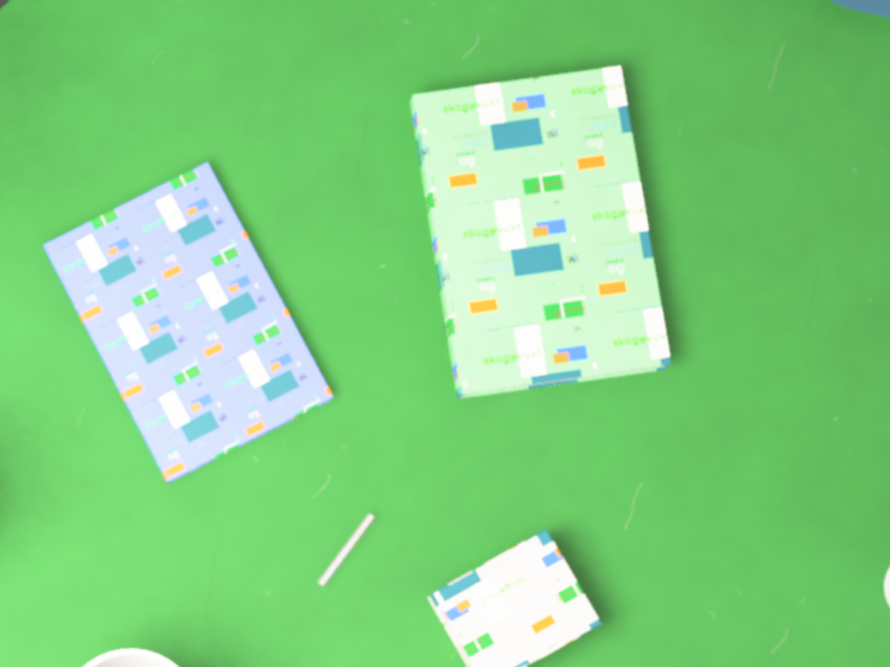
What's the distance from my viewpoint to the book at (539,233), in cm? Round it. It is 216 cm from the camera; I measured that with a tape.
216 cm
